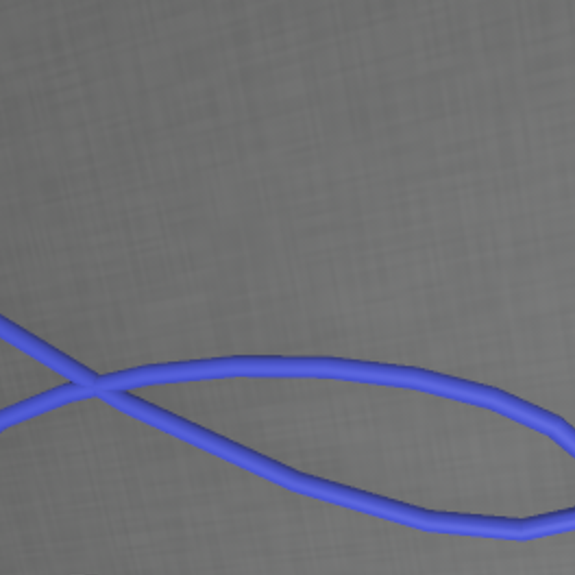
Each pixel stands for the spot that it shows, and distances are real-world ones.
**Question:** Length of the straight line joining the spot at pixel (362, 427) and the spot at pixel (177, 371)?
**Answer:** 1.9 in.

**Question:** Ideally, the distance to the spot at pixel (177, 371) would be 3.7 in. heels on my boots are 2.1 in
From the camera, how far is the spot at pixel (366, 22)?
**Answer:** 6.8 in.

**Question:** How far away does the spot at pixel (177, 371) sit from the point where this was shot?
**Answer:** 7.3 in.

